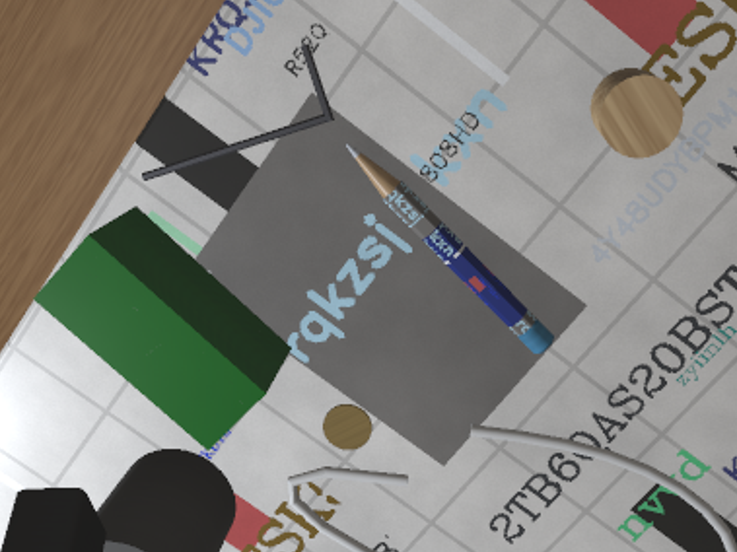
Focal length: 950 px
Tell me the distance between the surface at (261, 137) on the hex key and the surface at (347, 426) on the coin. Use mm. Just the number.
125

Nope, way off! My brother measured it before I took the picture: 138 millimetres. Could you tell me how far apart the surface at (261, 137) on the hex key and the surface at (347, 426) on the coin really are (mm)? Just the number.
138

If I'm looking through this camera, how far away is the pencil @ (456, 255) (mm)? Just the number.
402

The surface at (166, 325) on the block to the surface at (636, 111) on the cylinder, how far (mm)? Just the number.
200

